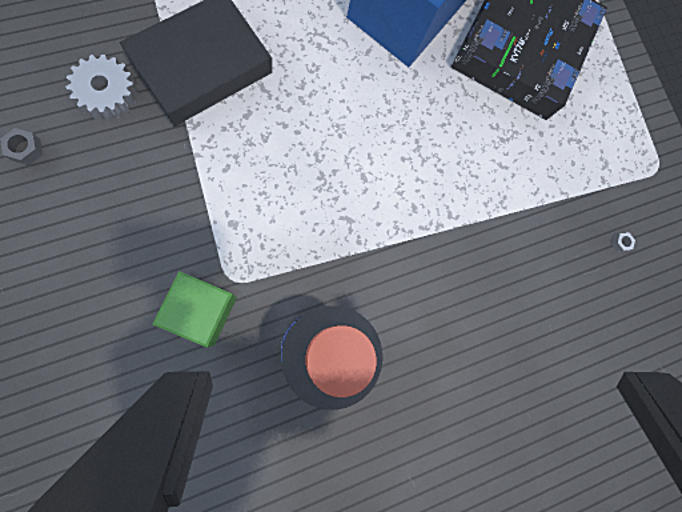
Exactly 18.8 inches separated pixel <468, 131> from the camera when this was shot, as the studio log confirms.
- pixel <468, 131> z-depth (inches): 18.8
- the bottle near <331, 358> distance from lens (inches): 10.7
